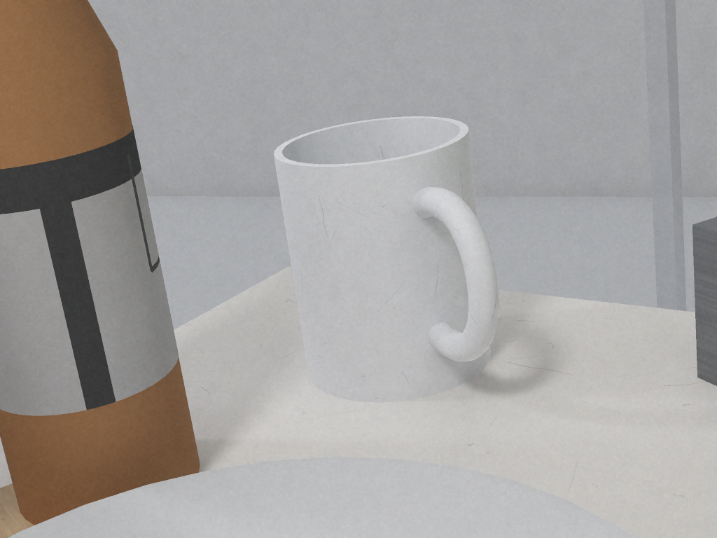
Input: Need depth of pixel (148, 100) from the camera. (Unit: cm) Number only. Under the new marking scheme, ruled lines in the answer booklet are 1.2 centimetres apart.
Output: 376.9
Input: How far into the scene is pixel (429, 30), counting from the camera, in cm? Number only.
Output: 325.9
